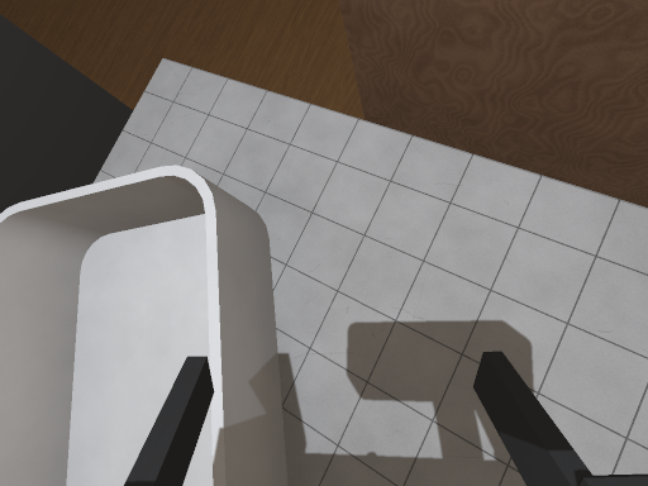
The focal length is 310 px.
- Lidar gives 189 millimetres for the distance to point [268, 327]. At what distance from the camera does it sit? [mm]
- 189 millimetres.
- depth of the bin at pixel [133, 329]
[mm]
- 221 millimetres.
